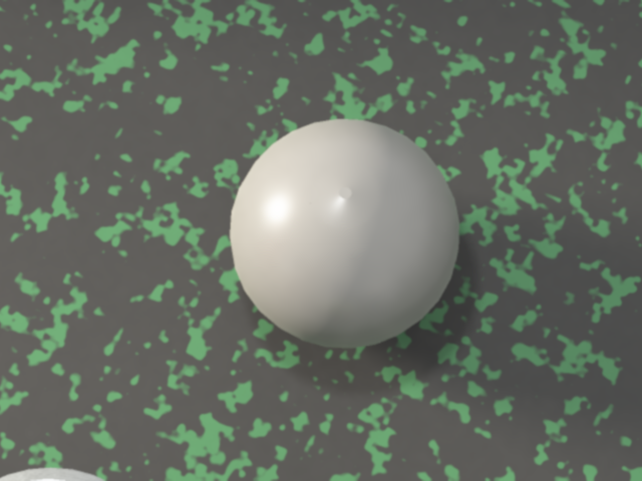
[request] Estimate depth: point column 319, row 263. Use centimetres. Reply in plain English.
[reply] That's 62 cm.
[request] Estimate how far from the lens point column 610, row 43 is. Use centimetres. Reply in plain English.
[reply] Roughly 71.5 cm.
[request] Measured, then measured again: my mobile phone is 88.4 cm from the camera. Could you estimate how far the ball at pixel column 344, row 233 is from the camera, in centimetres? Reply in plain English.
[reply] The camera is 61.8 cm from the ball at pixel column 344, row 233.
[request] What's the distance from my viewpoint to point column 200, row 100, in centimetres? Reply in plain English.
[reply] The depth is 70.9 cm.
